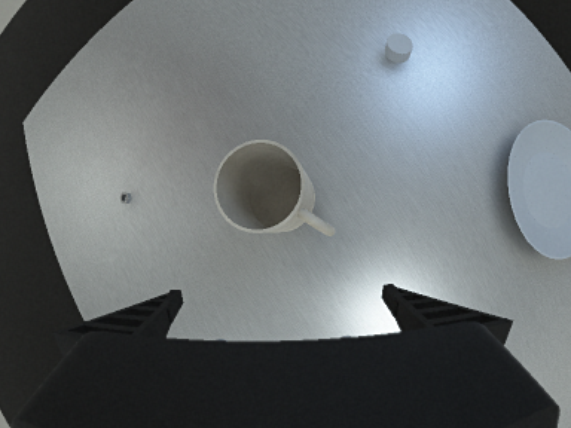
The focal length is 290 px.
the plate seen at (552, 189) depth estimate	0.288 m.
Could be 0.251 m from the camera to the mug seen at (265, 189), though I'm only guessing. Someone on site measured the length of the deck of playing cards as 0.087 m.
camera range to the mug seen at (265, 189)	0.36 m.
